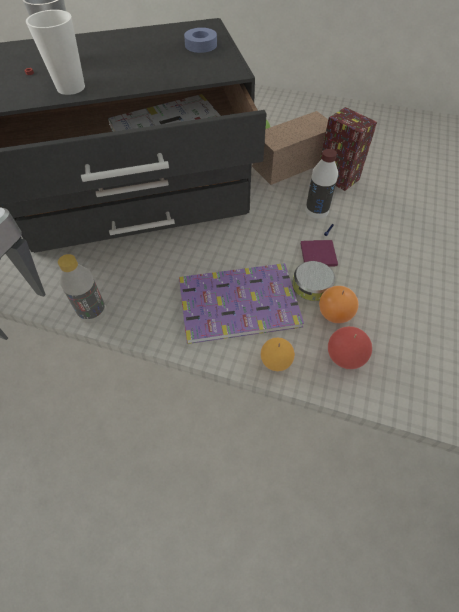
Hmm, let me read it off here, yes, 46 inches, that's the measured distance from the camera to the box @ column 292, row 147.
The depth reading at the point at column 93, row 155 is 30.7 inches.
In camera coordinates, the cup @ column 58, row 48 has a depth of 29.5 inches.
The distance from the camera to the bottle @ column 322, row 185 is 41.7 inches.
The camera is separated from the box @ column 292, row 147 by 46 inches.
